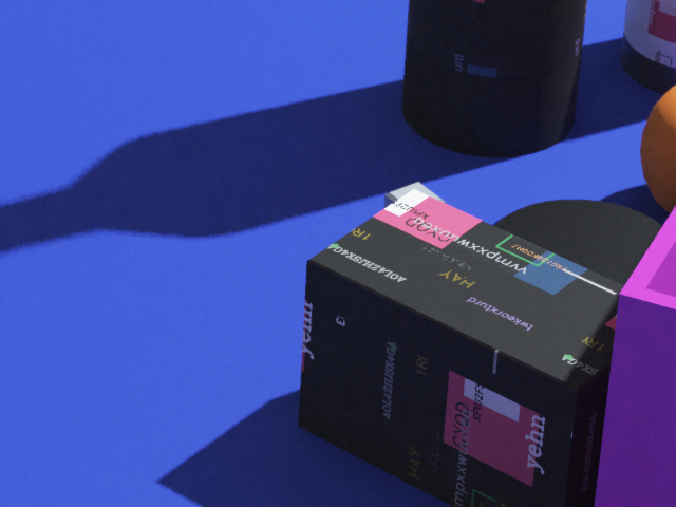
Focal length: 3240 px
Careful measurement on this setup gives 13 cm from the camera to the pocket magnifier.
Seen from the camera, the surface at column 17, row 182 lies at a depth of 135 cm.
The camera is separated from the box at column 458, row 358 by 115 cm.
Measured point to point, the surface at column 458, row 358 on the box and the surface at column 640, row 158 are 22 cm apart.
